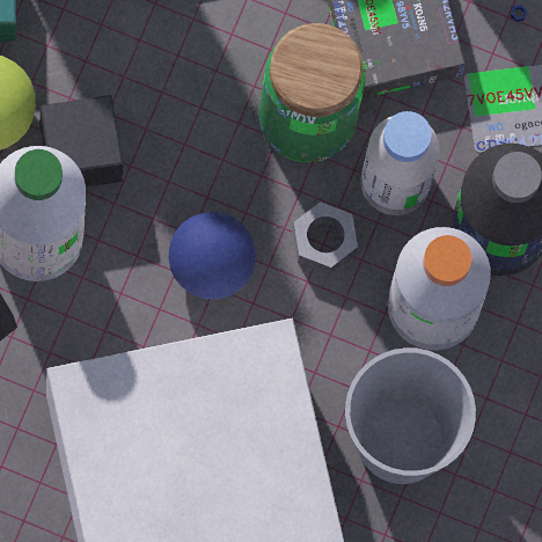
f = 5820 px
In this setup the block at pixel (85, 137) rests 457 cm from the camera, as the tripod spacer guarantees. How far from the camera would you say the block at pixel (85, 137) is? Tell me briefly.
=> The depth is 457 cm.
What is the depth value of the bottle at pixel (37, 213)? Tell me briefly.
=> Depth: 444 cm.
